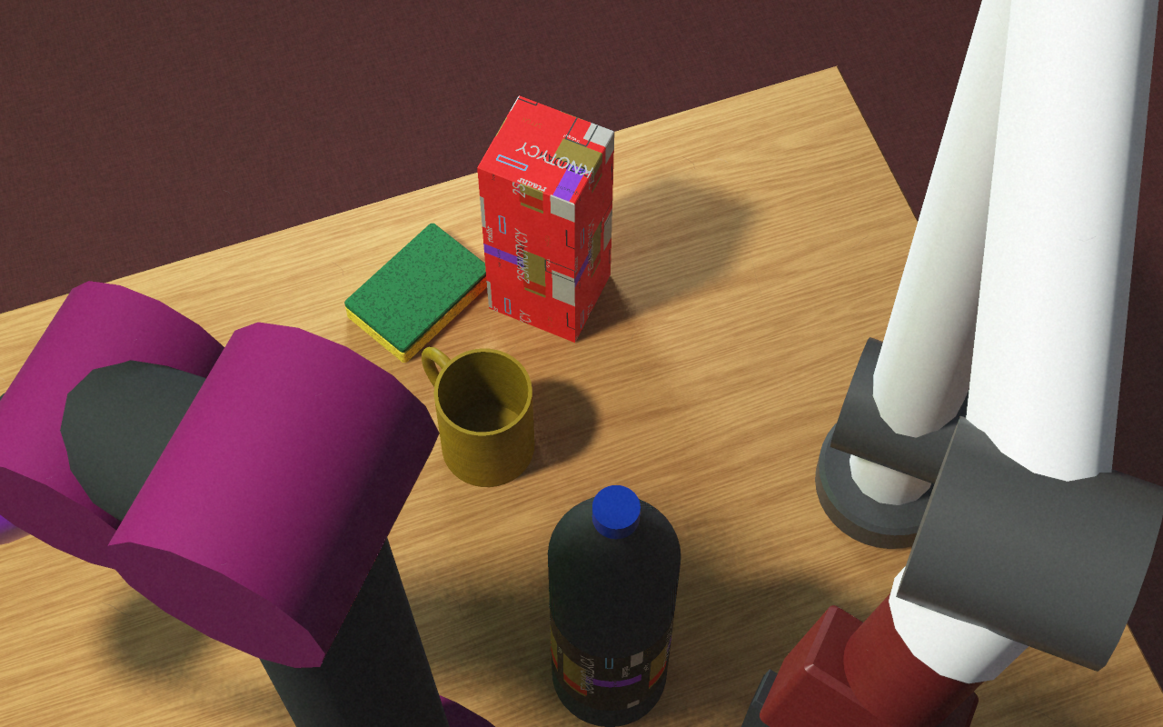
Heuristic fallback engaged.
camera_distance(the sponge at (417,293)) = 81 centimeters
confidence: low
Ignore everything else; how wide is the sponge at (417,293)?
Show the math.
Depth ≈ 160.3 cm
Edges: (388, 260), (447, 323)
Span in pixels = √((447 - 388)² + (323 - 260)²) = 86 px
Focal length ≈ 1920 px
Actual span = depth · span in pixels / focal length = 160.3 · 86 / 1920 = 7.2 cm
